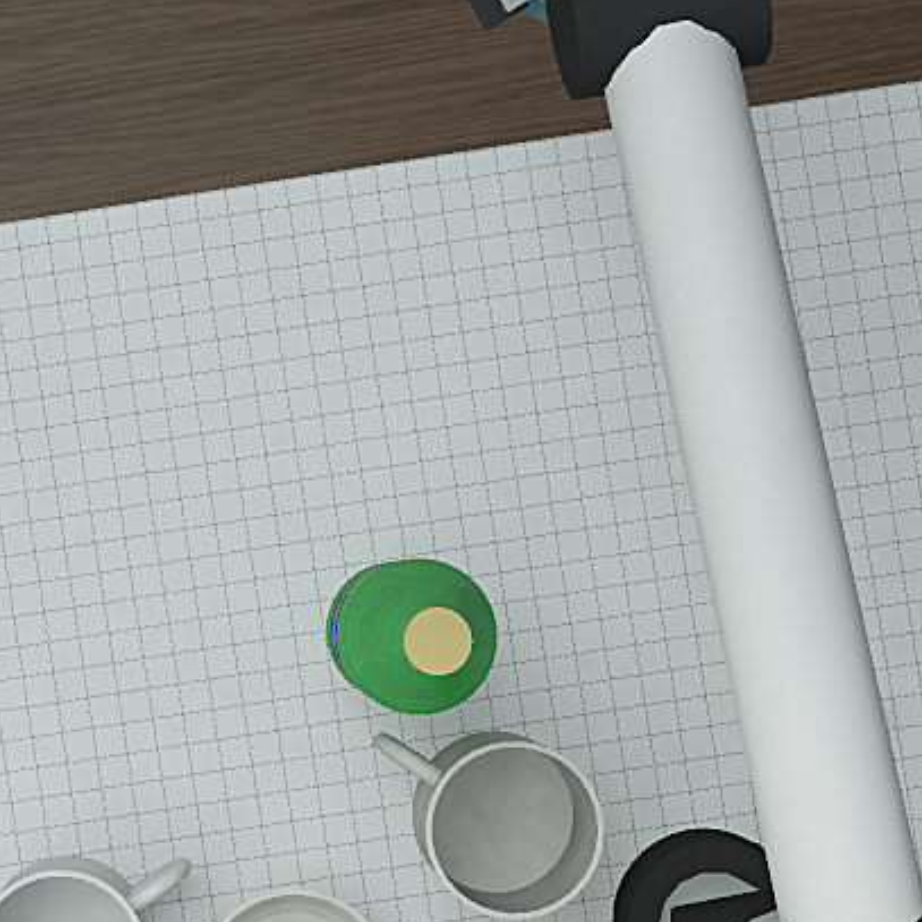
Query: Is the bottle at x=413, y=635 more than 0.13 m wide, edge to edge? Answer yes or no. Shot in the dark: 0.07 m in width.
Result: no
